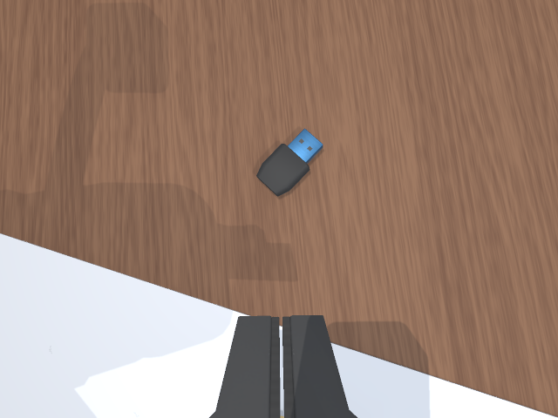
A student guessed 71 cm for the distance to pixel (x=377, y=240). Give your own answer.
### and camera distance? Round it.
It's about 15 cm away.

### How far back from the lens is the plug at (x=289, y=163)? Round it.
It's roughly 15 cm from the lens.

